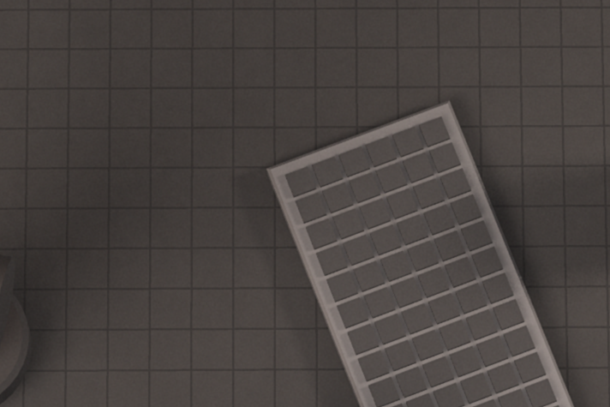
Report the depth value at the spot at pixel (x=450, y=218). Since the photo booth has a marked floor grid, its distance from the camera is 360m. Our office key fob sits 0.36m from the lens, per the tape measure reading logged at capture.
Roughly 2.91m. The 360m figure must have the wrong number or unit.
